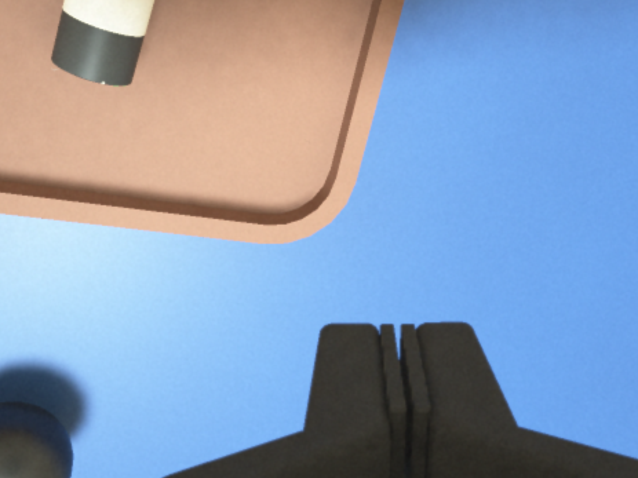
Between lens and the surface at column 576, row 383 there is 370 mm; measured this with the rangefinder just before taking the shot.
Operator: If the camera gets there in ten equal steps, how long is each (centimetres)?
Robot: 3.7 cm
